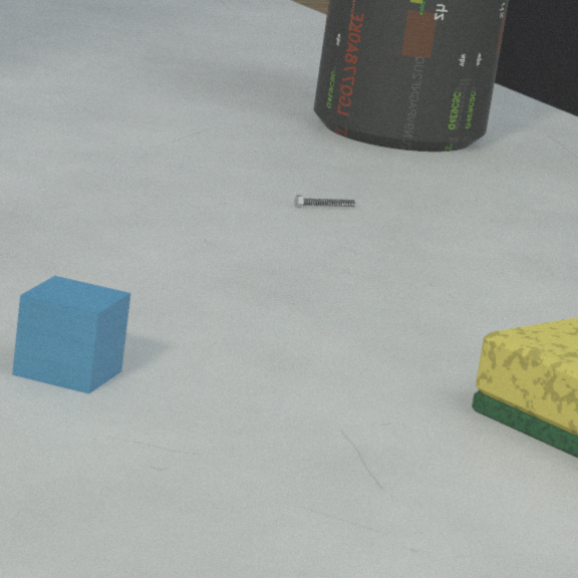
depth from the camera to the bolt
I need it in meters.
about 0.919 meters
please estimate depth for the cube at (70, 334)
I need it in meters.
about 0.688 meters
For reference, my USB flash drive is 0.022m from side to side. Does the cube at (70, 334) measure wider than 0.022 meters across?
yes
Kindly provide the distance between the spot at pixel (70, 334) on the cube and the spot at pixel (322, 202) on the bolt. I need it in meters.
about 0.257 meters
